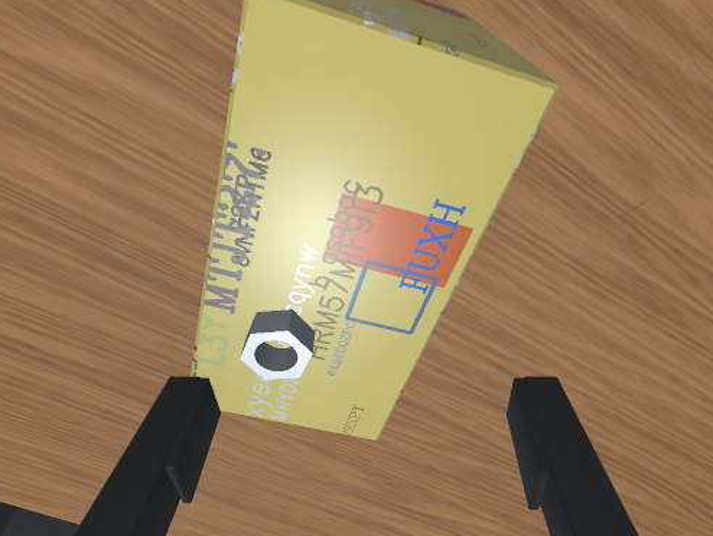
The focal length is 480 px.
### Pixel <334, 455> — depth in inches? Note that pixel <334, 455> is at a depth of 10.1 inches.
10.1 inches

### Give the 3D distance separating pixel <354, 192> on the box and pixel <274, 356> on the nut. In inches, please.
~1.6 inches

